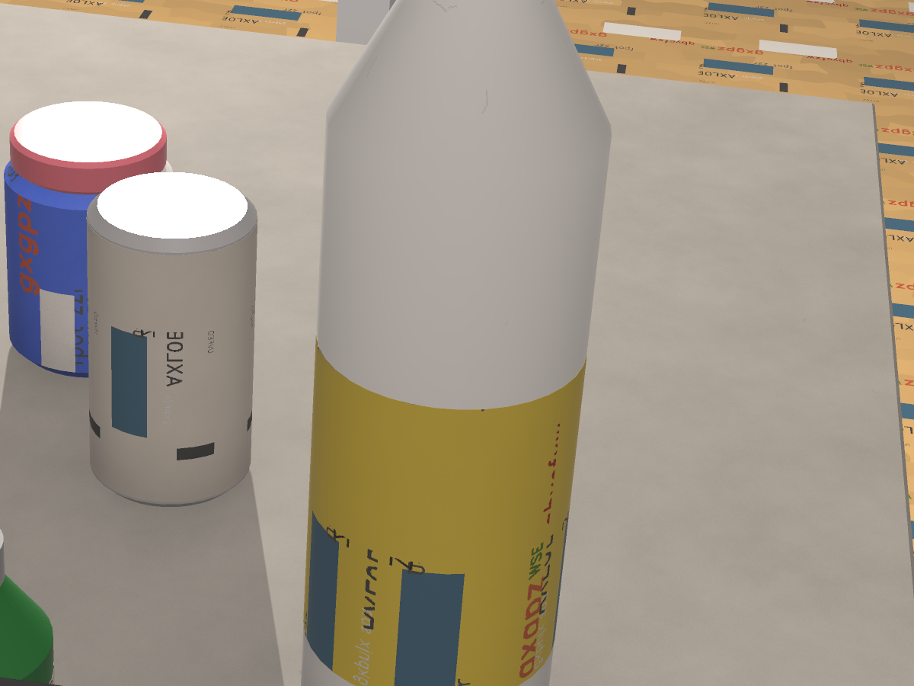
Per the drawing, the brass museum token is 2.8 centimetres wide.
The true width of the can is 6.5 centimetres.
